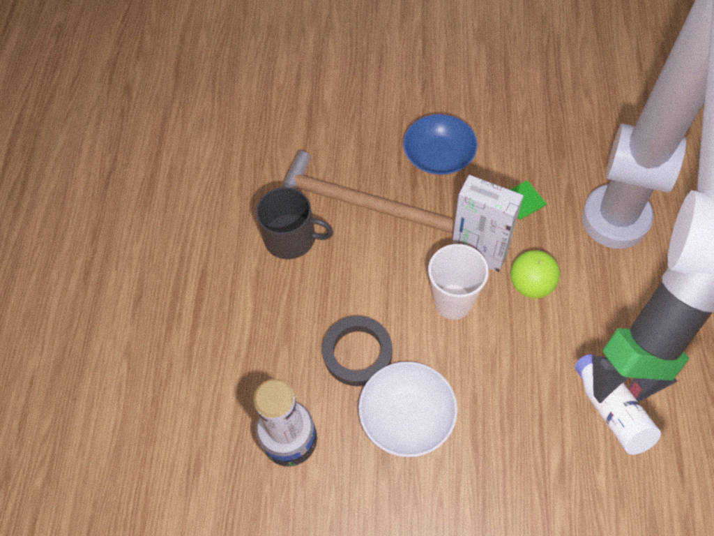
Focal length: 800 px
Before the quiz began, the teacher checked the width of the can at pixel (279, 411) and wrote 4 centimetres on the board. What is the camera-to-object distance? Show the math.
Physical span ≈ 4.0 cm (as stated)
Opposite edges: (261, 419), (296, 403)
Span in the image = √((296 - 261)² + (419 - 403)²) = 38 px
Distance from the camera = focal length × physical span / span in the image = 800 × 4.0 / 38 = 84.2 cm
